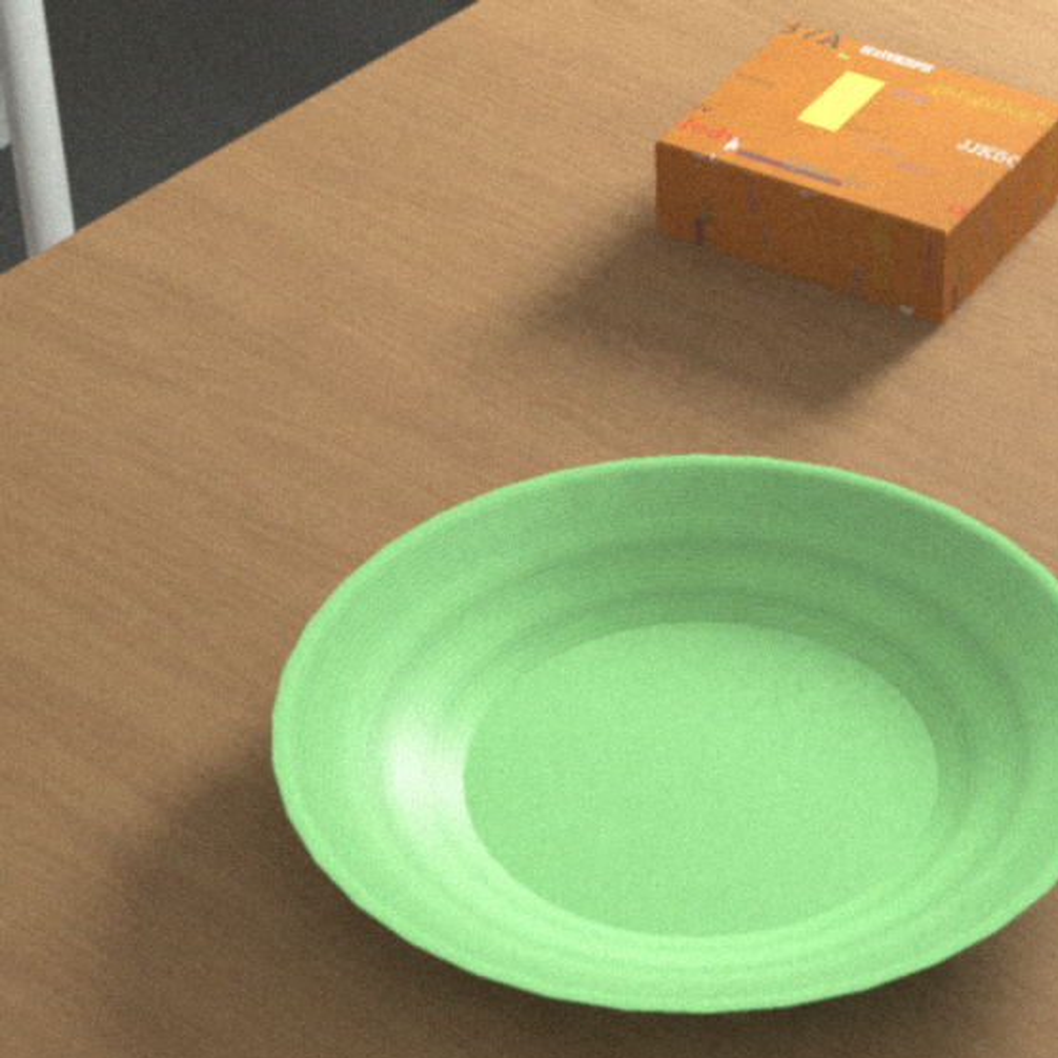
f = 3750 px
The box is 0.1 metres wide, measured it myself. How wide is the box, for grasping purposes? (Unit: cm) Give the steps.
Physical size = 10.0 cm (given)
There's nothing to calculate: the width is 10.0 cm.
